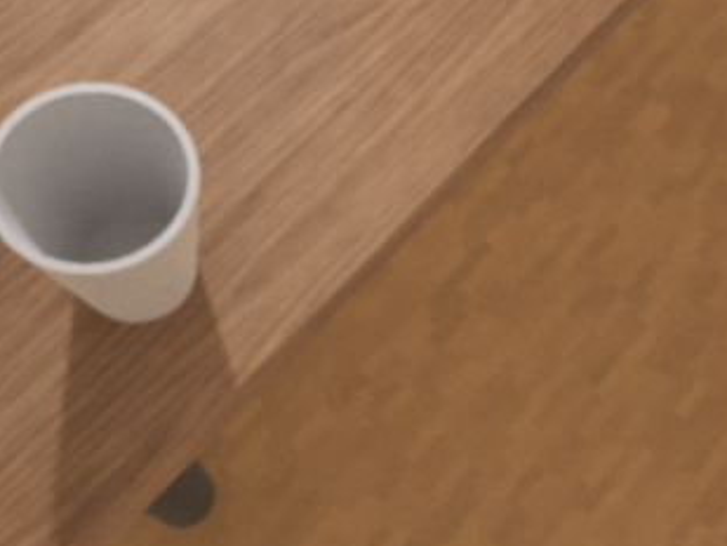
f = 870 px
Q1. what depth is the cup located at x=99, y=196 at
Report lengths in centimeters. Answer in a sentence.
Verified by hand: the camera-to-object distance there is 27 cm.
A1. The camera depth at the cup located at x=99, y=196 is 27 cm.

